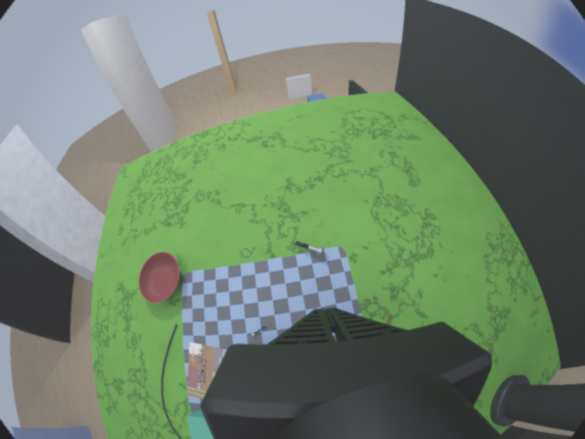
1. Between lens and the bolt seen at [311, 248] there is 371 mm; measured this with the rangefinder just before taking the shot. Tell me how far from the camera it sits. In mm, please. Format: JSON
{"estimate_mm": 371}
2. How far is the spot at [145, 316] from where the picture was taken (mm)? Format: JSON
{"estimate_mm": 342}
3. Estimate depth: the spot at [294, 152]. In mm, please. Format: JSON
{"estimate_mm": 519}
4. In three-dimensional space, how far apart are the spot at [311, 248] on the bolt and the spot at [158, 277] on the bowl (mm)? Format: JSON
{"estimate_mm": 311}
